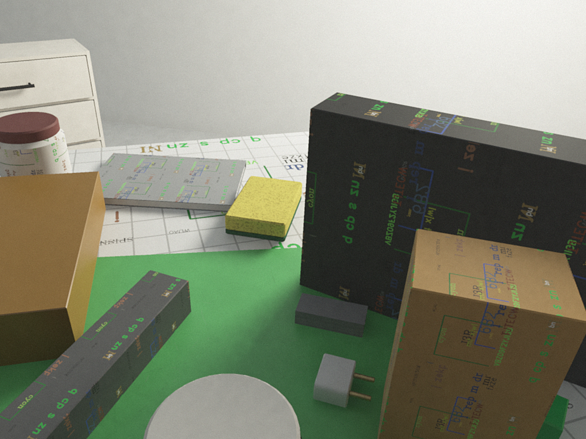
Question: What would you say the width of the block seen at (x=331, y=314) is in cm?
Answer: 3

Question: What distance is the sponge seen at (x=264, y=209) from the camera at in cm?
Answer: 59.6

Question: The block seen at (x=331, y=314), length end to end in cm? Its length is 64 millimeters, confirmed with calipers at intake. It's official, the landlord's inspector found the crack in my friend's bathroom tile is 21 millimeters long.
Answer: 6.4

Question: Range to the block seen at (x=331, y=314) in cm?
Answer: 45.3

